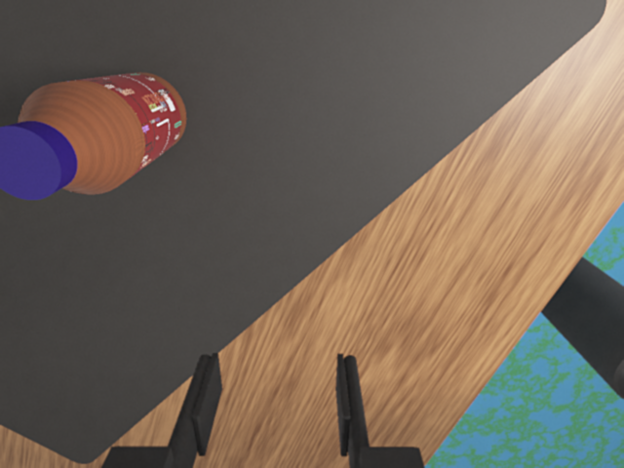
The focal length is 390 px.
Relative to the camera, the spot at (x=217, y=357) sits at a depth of 13.1 cm.
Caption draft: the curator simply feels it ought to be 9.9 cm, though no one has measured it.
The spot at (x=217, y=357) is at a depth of 13.1 cm.
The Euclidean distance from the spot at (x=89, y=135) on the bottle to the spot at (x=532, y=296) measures 37.6 cm.
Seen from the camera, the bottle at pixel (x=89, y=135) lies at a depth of 17.5 cm.
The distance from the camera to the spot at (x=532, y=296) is 36.6 cm.
